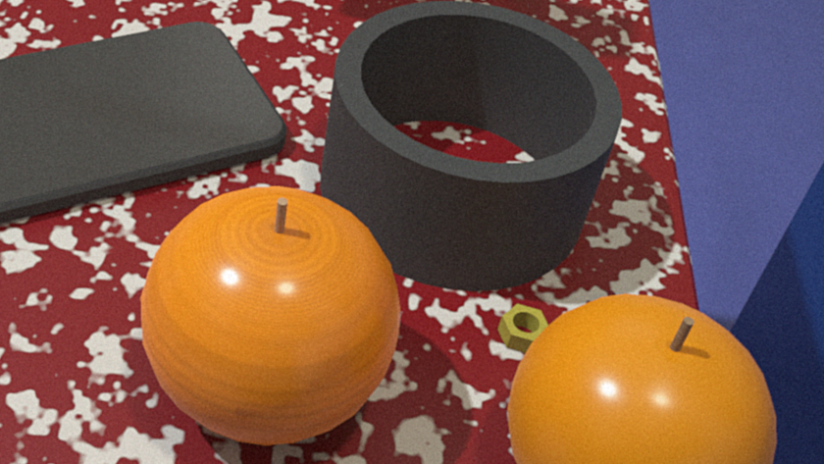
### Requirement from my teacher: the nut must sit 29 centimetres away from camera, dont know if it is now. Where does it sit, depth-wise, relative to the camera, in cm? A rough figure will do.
34 centimetres

